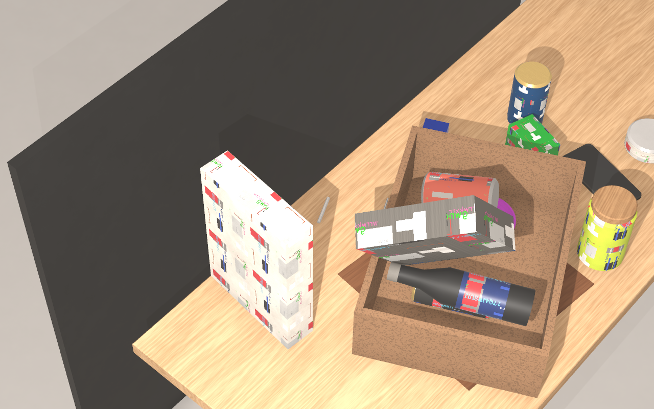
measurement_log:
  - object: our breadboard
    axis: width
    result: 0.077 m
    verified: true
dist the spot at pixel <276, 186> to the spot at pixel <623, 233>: 0.8 m
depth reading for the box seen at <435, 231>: 1.9 m
